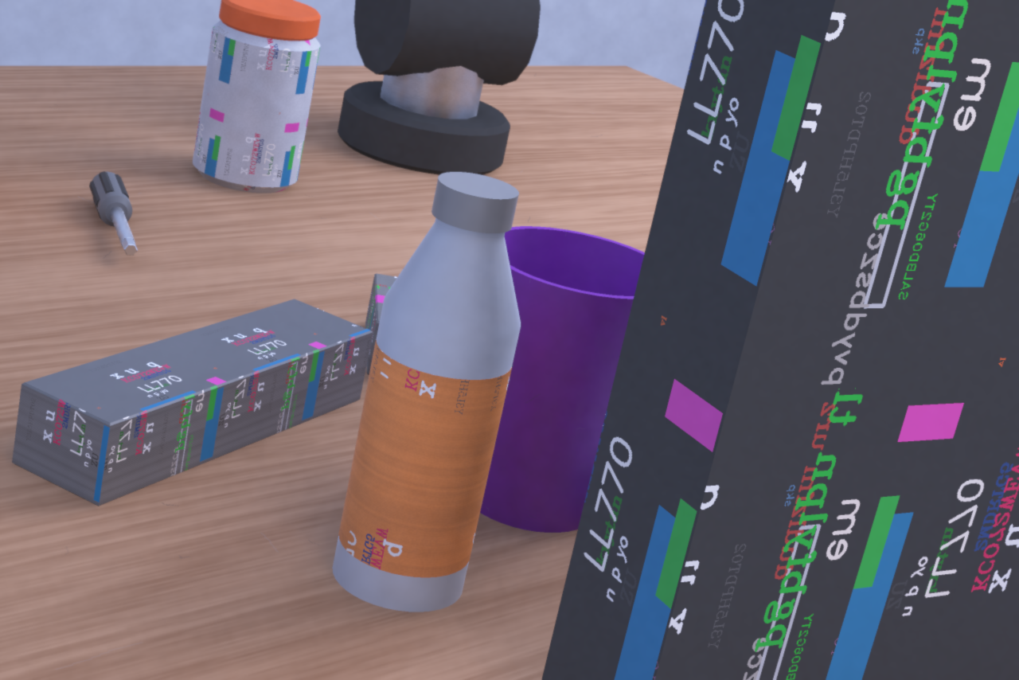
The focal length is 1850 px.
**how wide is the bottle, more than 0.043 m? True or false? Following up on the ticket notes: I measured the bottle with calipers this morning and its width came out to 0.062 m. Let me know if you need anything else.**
True.

